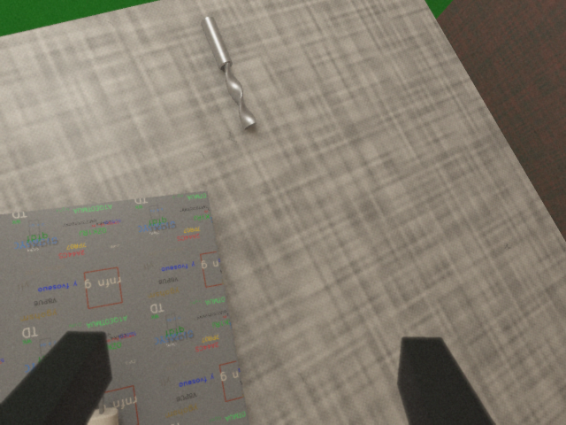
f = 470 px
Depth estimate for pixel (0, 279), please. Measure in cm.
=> 21 centimetres
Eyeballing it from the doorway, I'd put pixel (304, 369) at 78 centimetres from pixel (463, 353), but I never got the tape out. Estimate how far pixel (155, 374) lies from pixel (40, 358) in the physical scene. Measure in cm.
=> 5 centimetres
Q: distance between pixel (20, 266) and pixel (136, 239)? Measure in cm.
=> 5.1 centimetres
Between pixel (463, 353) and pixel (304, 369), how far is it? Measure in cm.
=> 10.2 centimetres
